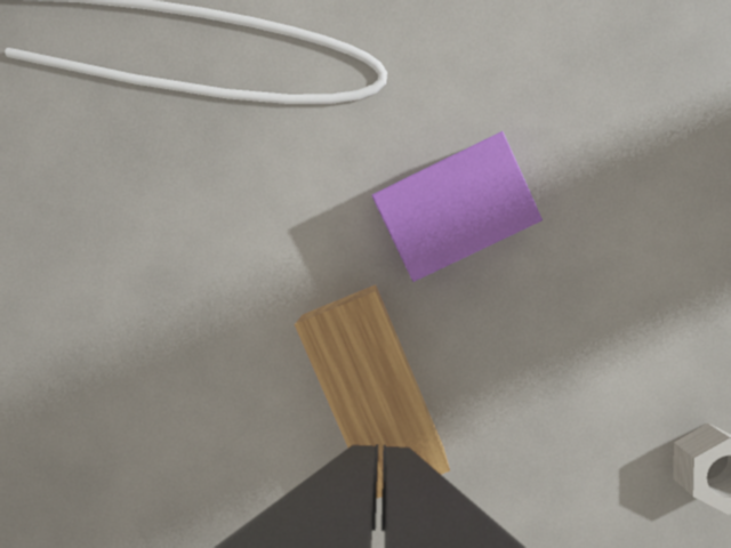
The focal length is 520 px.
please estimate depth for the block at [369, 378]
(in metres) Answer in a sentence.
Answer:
The depth of the block at [369, 378] is 0.184m.
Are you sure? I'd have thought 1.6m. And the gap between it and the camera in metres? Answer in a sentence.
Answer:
The camera is separated from the block at [369, 378] by 0.184m.
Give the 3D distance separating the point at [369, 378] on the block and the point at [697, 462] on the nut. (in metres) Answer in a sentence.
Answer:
The Euclidean distance from the point at [369, 378] on the block to the point at [697, 462] on the nut measures 0.124m.
